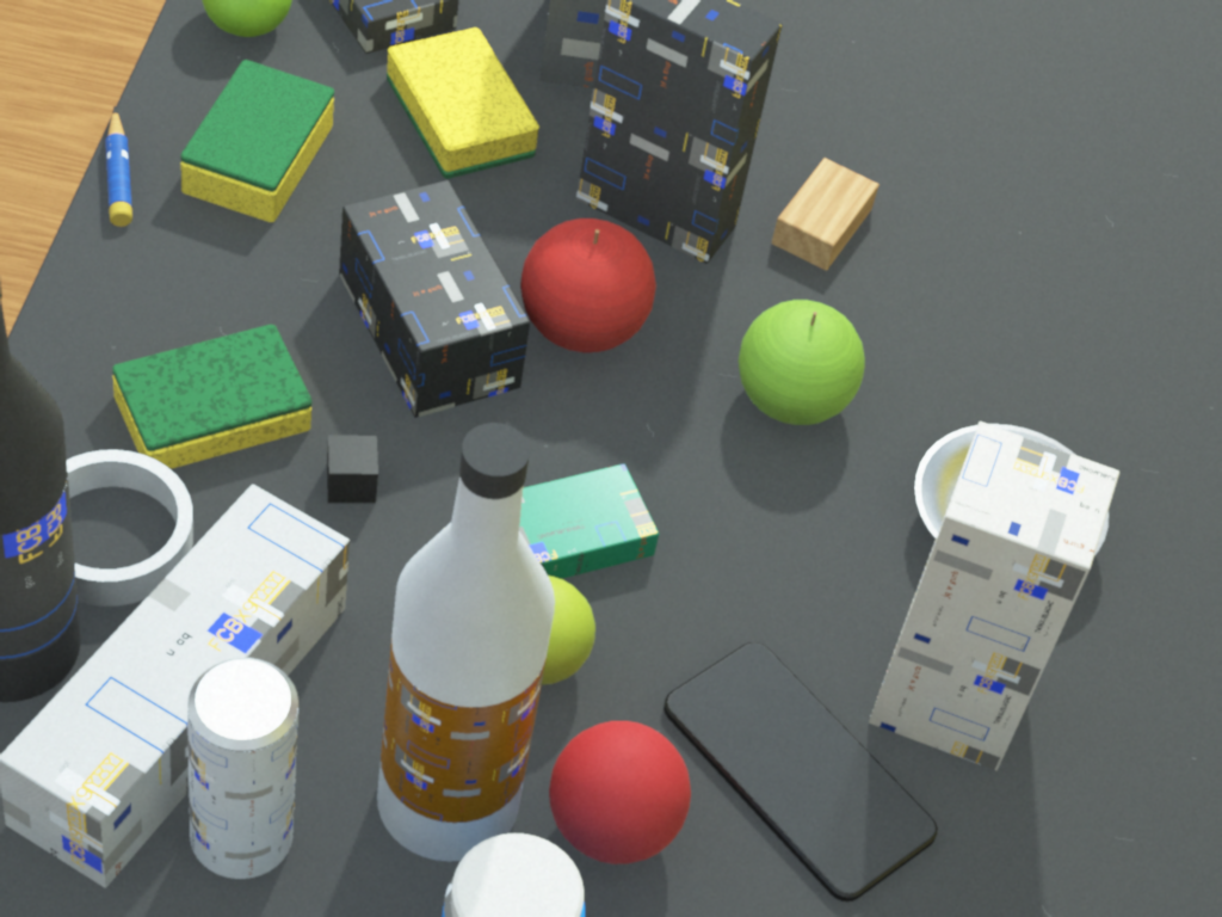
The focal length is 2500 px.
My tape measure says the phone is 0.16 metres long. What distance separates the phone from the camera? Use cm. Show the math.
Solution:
True size: about 16.0 cm (your figure)
Edge pixels: (708, 668), (895, 871)
Size in the image = sqrt((895 - 708)^2 + (871 - 668)^2) = 276 px
Distance from the camera = focal length * true size / size in the image = 2500 * 16.0 / 276 = 144.9 cm
